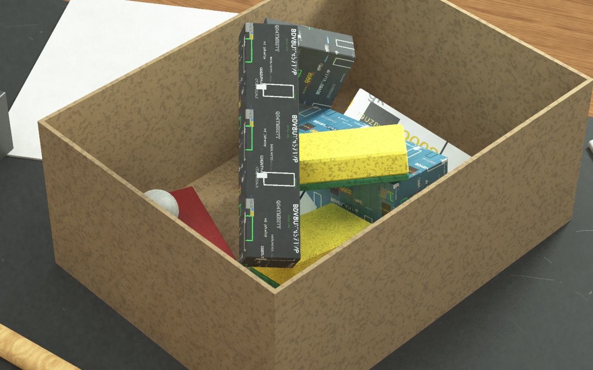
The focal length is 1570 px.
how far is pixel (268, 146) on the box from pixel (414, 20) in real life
0.32 m
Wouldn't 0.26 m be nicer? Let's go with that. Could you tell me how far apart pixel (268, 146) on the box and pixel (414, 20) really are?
0.32 m
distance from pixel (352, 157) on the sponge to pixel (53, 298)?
0.32 m
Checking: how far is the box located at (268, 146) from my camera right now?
1.3 m
